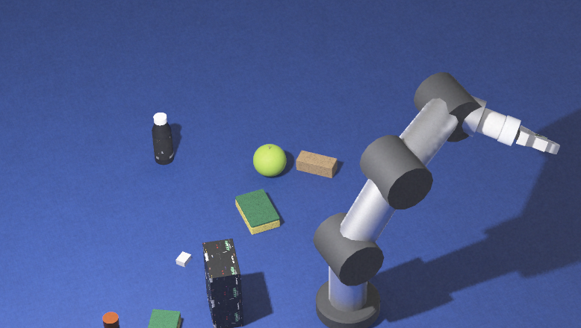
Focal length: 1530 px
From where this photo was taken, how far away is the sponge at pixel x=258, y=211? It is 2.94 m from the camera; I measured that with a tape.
2.94 m
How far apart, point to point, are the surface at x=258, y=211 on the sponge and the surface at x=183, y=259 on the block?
Around 0.18 m
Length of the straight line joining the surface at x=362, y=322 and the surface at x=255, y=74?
Around 0.76 m
